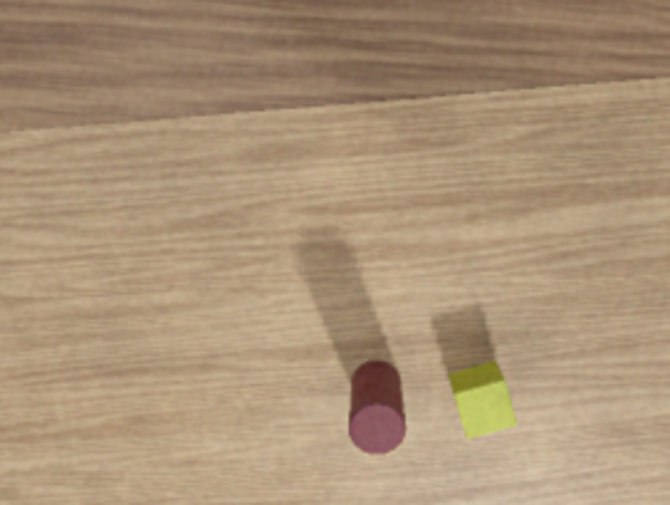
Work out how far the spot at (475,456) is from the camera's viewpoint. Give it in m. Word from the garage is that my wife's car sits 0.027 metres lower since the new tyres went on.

The camera is 0.444 metres from the spot at (475,456).

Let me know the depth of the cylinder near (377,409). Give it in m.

0.369 metres.

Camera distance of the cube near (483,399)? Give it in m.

The depth is 0.401 metres.

